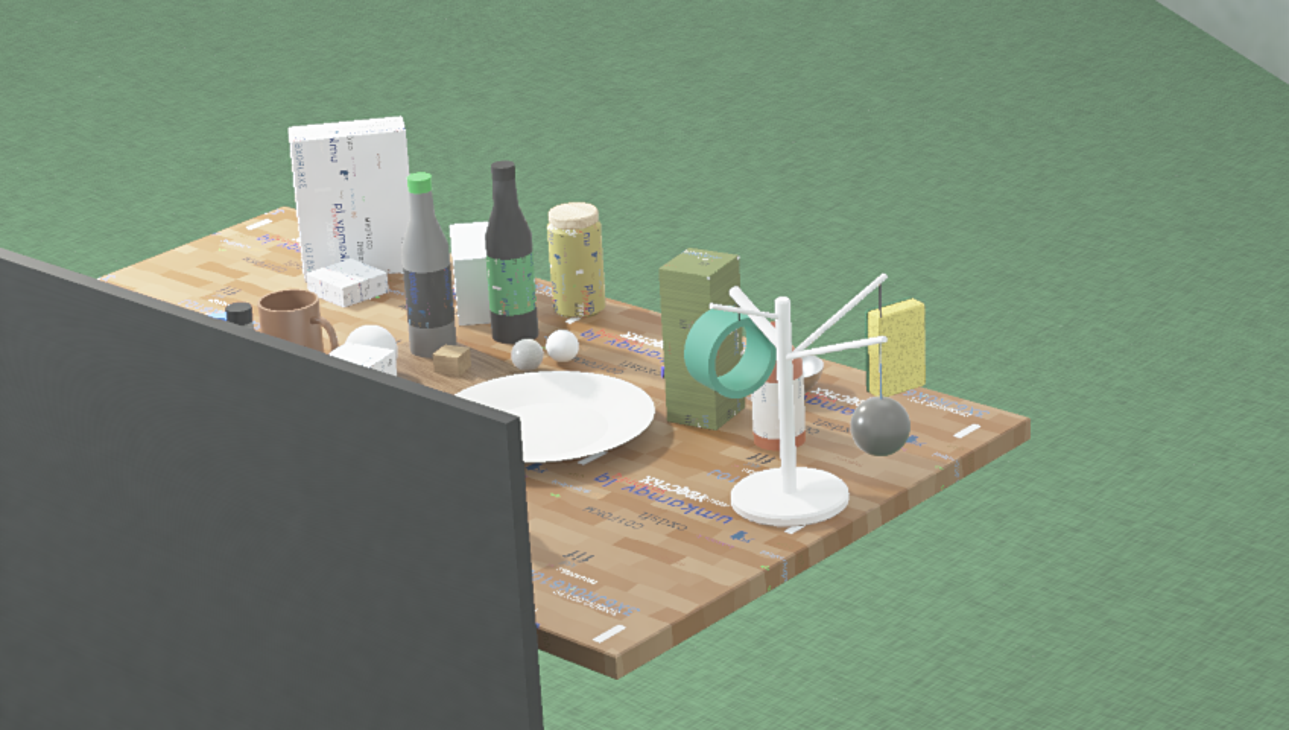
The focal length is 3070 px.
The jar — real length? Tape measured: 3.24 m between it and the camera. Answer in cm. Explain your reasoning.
Distance = 324.0 cm (from the question)
Edges: (572, 204), (579, 318)
Size in the image = √((579 - 572)² + (318 - 204)²) = 114 px
Physical size = distance · size in the image / focal length = 324.0 · 114 / 3070 = 12.0 cm
